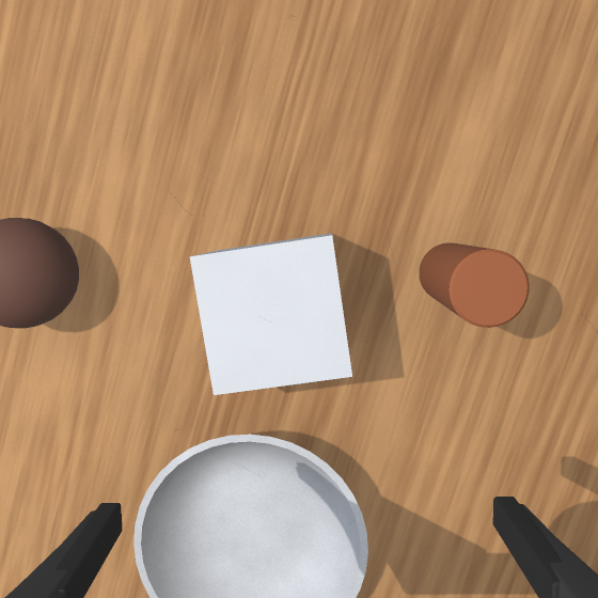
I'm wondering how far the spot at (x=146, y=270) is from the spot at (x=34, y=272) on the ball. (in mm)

48 mm

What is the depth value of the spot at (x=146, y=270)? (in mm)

250 mm

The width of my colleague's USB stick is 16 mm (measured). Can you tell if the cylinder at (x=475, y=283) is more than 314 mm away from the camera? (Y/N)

N

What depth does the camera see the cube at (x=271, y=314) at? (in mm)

200 mm

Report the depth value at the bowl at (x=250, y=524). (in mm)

257 mm

